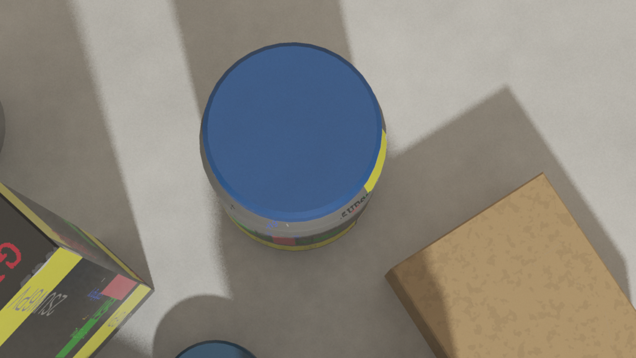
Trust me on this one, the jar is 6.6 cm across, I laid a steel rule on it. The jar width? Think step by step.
Real size ≈ 6.6 cm, as given
No estimate is needed, so the answer is 6.6 cm.
